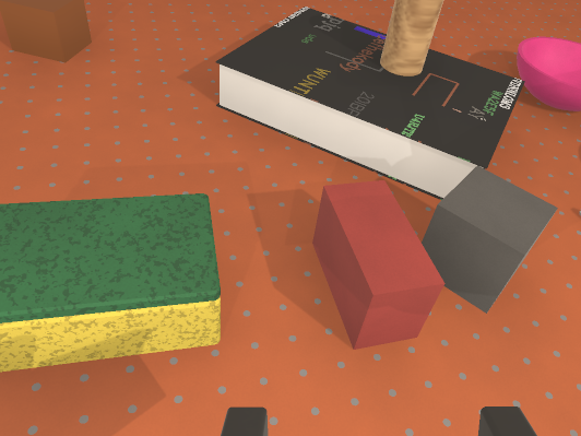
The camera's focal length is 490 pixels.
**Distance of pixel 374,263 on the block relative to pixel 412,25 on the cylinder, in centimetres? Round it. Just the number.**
19

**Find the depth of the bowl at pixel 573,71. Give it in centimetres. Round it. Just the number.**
43

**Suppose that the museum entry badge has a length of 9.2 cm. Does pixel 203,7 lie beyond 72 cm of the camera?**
No

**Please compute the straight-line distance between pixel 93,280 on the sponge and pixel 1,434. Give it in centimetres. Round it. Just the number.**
6

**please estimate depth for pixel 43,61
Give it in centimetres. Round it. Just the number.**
37

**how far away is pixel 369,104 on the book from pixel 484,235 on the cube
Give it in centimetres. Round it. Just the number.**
12

